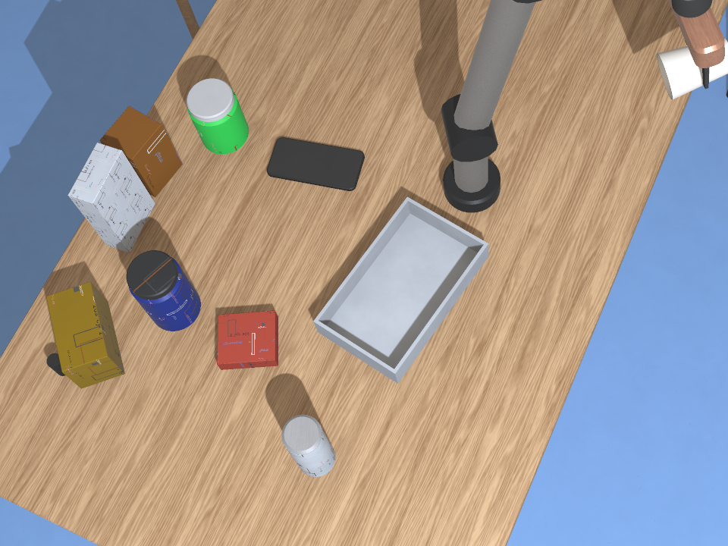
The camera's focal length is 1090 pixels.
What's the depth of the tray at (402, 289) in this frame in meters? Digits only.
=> 1.61
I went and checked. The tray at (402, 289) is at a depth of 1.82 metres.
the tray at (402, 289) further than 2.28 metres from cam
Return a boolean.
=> False
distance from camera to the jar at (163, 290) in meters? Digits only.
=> 1.7
